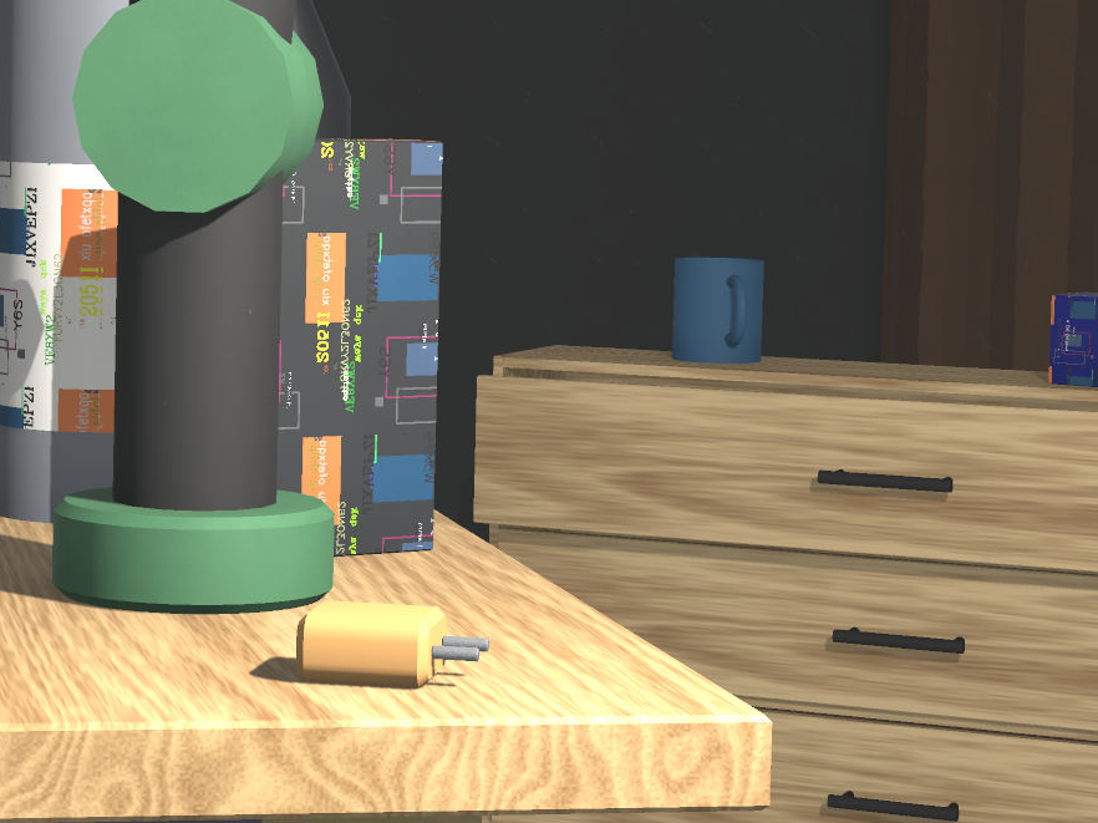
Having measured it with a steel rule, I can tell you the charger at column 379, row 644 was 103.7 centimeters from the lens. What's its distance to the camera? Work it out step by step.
Distance ≈ 103.7 cm (from the question)
There's nothing to calculate: the depth is 103.7 cm.
